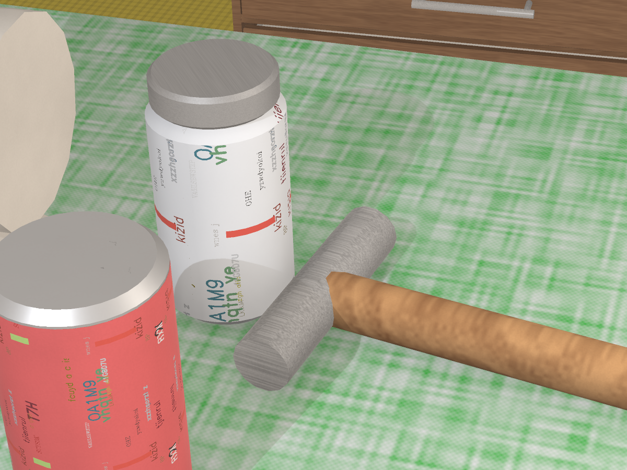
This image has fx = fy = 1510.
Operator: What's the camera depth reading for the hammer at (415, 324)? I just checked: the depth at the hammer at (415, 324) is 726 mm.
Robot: 726 mm
